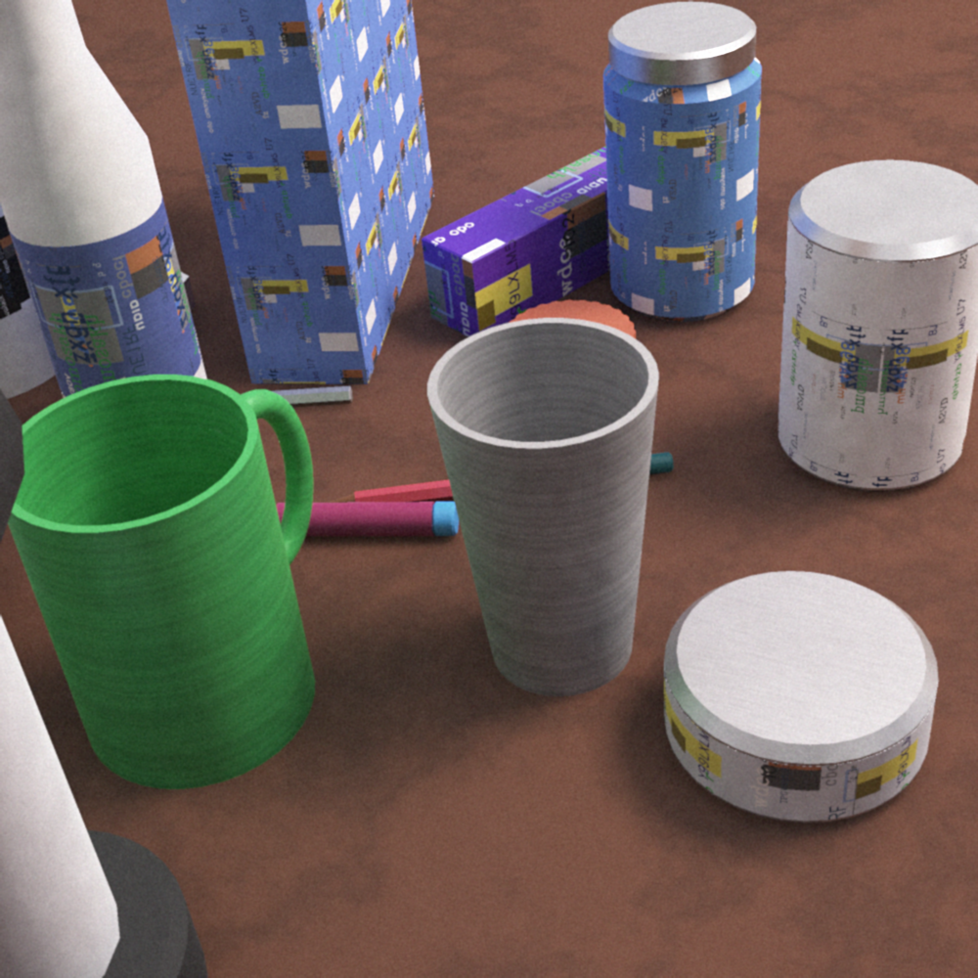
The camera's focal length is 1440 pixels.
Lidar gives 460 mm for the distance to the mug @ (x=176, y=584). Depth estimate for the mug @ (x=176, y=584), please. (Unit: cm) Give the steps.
Distance: about 46.0 cm (from the question)
Answer: 46.0 cm
